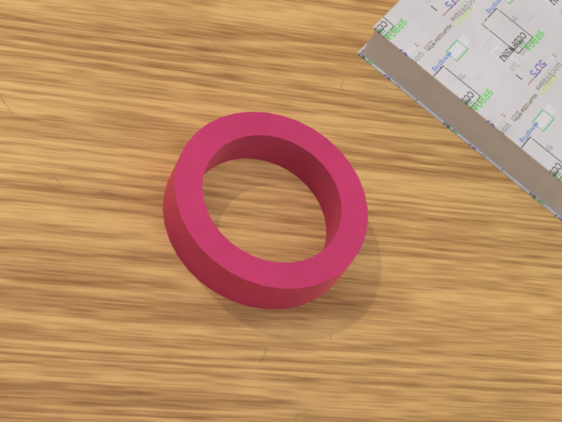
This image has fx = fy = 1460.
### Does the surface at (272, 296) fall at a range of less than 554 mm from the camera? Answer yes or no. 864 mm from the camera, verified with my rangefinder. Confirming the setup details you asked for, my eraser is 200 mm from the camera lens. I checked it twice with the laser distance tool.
no

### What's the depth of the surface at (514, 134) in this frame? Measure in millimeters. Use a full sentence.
The surface at (514, 134) has a depth from the camera of 970 mm.

